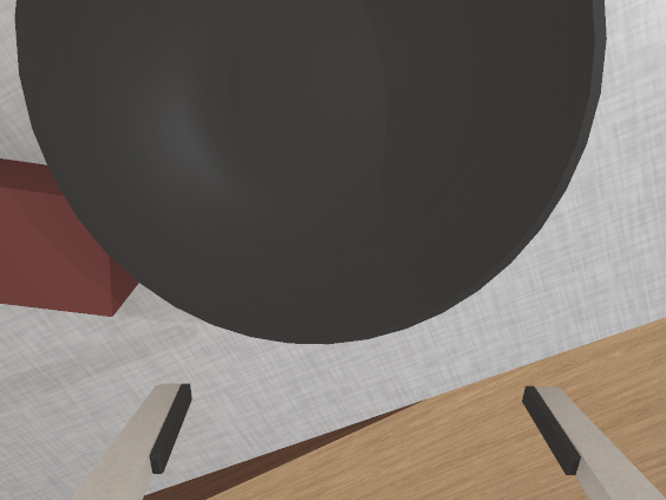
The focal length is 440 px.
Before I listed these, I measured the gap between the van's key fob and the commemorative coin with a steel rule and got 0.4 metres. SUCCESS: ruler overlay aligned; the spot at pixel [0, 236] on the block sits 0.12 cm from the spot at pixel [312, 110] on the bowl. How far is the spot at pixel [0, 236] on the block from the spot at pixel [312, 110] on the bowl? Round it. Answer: It looks closer to 0.12 metres, so I'd double-check that 0.12 cm.
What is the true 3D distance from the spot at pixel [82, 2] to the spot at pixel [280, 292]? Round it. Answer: About 0.11 metres.
